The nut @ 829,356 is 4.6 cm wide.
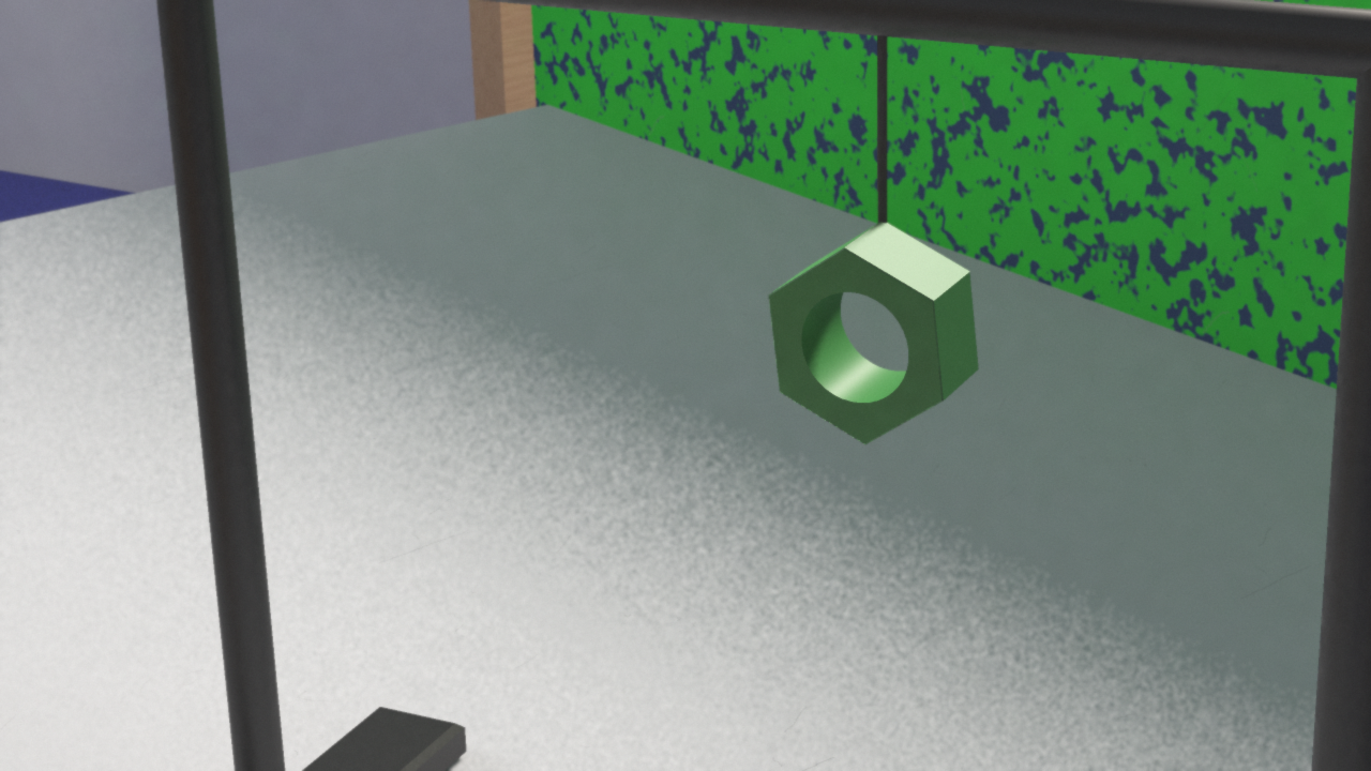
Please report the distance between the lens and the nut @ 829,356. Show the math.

Actual size ≈ 4.6 cm (your figure)
Edges: (781, 392), (969, 275)
Size in pixels = sqrt((969 - 781)^2 + (392 - 275)^2) = 221 px
Focal length ≈ 2680 px
Depth = focal length * actual size / size in pixels = 2680 * 4.6 / 221 = 55.8 cm
